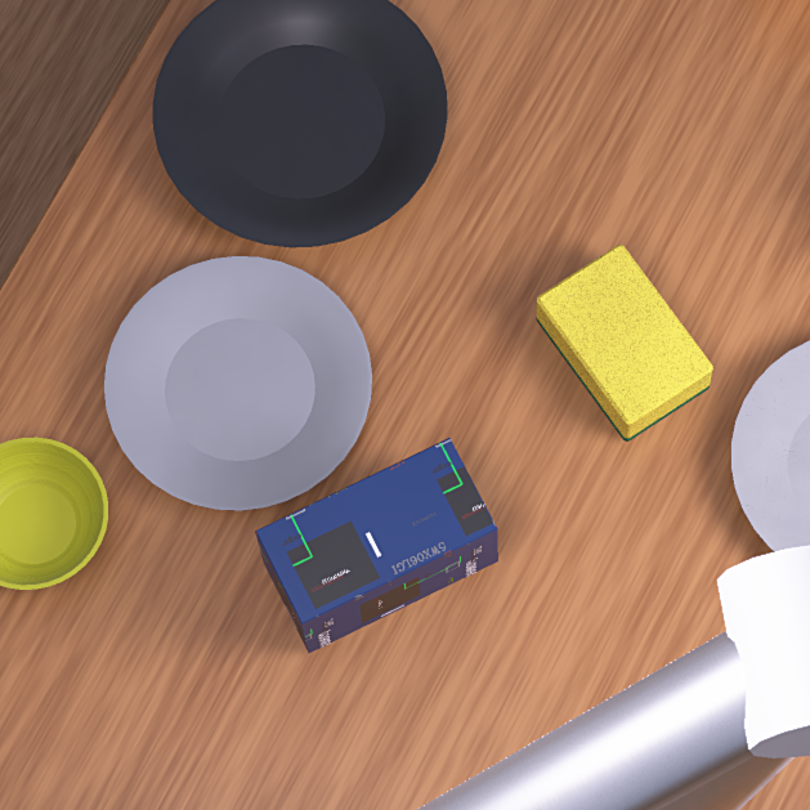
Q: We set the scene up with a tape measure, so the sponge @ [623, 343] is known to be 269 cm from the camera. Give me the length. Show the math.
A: Depth = 269.0 cm (from the question)
Opposite edges: (573, 273), (674, 411)
Apparent size = √((674 - 573)² + (411 - 273)²) = 171 px
Focal length ≈ 3240 px
Actual size = depth · apparent size / focal length = 269.0 · 171 / 3240 = 14.2 cm
